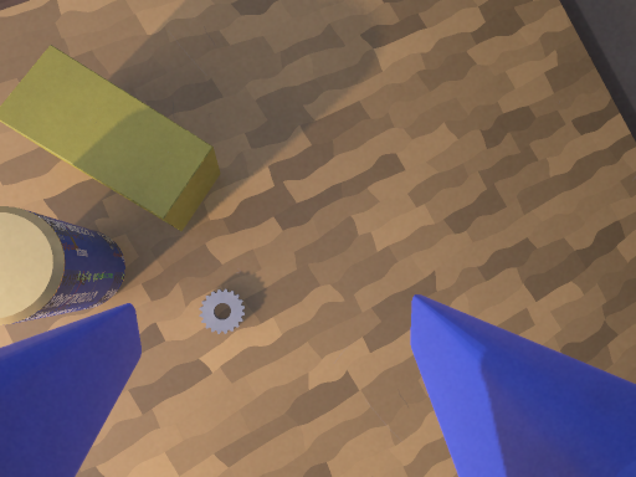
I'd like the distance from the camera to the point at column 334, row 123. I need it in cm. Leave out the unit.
38.5

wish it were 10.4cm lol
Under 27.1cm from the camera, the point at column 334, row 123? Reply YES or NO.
NO

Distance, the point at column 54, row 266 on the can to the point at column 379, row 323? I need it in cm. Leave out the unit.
26.4

